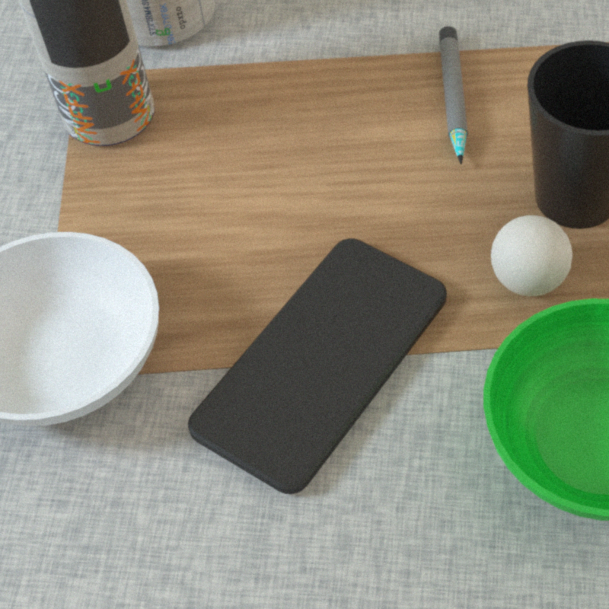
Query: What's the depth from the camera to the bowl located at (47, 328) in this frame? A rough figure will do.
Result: roughly 61 centimetres
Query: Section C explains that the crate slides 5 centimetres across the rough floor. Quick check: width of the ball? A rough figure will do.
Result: roughly 4 centimetres
